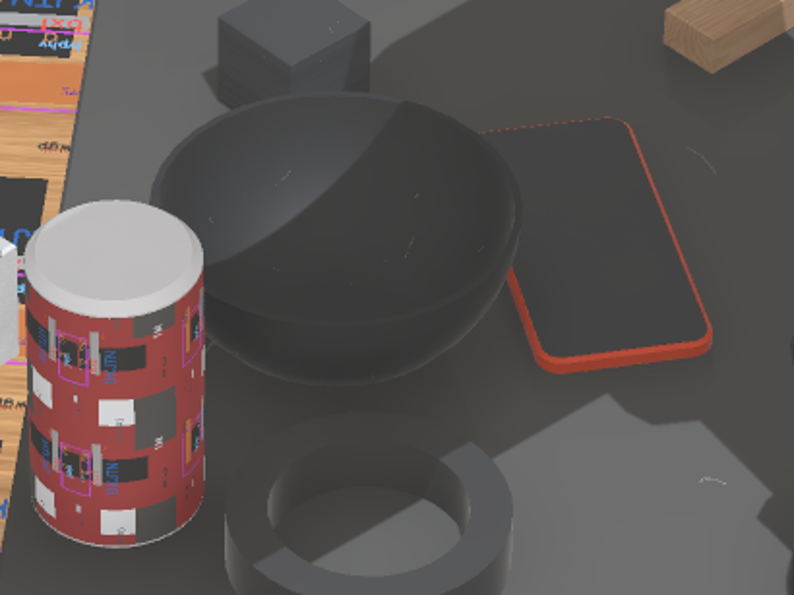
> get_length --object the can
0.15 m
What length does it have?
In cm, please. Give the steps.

Physical size ≈ 15.0 cm (your figure)
Answer: 15.0 cm
